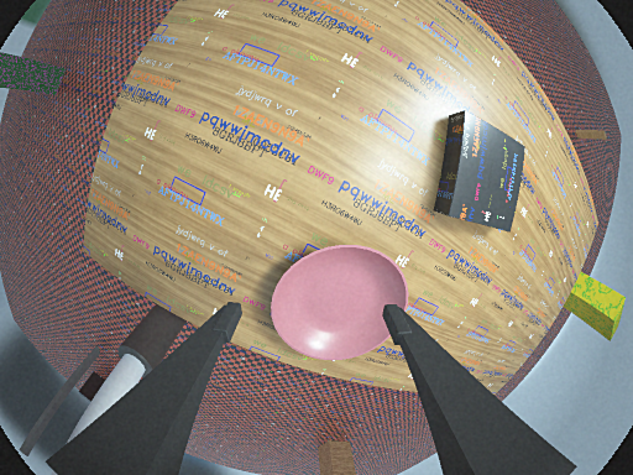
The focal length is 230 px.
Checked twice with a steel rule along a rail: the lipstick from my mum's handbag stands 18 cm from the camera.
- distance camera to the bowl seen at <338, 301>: 30 cm.
